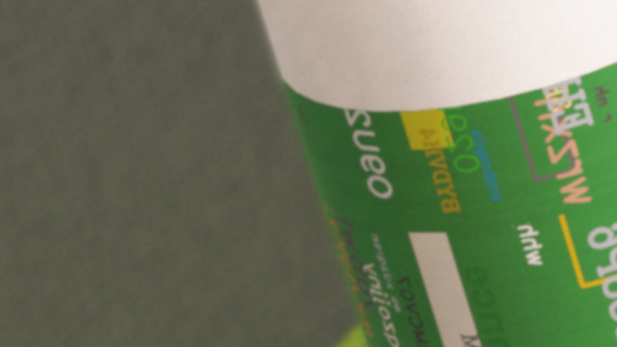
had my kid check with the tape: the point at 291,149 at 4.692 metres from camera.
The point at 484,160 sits 0.923 metres from the camera.
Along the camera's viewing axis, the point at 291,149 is 4.692 metres out.
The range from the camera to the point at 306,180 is 4.708 metres.
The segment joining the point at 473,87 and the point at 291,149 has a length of 3.773 metres.
